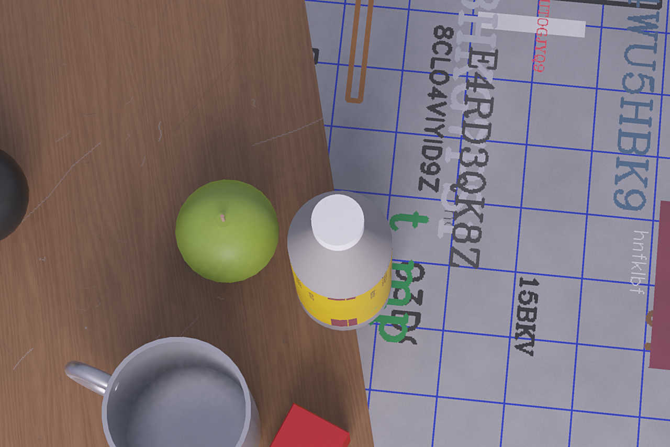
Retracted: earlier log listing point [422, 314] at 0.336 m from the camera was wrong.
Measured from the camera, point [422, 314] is 1.249 m away.
